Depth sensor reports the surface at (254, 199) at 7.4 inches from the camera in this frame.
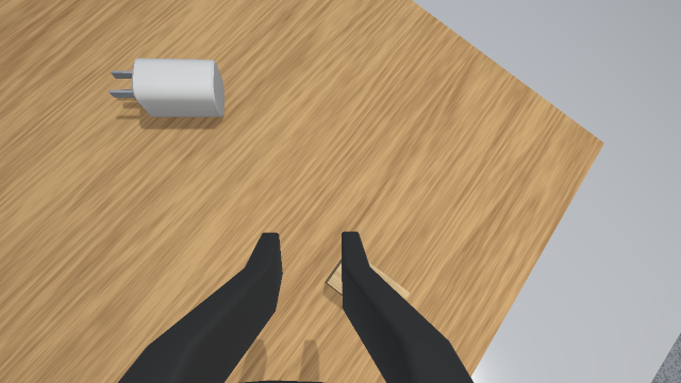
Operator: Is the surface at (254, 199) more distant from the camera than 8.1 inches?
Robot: no
